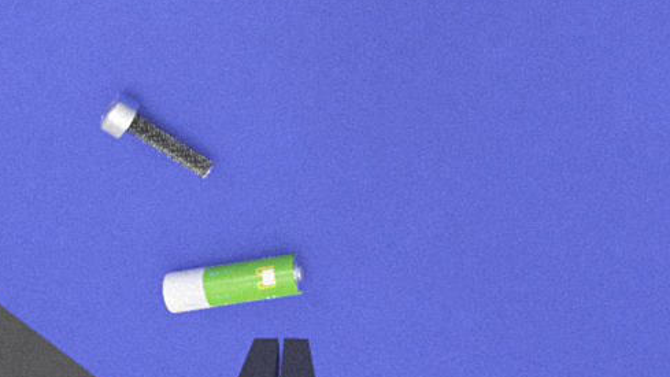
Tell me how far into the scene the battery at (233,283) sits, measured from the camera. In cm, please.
42.4 centimeters
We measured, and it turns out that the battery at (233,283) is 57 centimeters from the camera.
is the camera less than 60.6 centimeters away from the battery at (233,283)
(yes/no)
Yes
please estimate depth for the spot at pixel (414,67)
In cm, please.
49.1 centimeters
